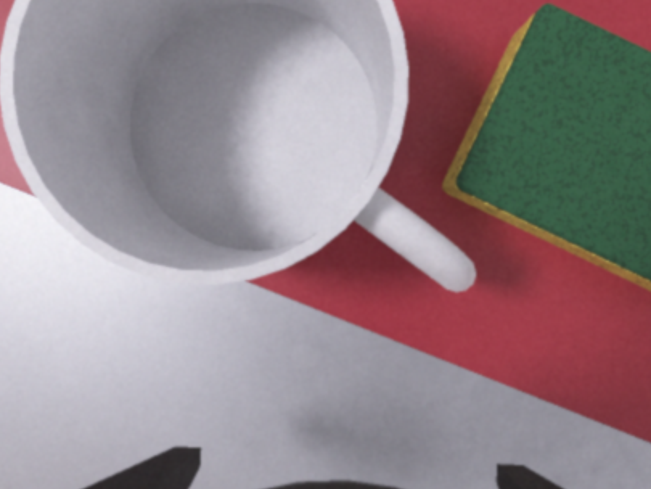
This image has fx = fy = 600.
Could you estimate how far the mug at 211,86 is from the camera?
20.3 centimeters.
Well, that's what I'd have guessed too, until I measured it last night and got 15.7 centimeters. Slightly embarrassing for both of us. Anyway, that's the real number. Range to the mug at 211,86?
15.7 centimeters.
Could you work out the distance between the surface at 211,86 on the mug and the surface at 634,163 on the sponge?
10.6 centimeters.
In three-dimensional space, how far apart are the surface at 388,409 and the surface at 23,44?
12 centimeters.
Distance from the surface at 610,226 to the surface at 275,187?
8.2 centimeters.
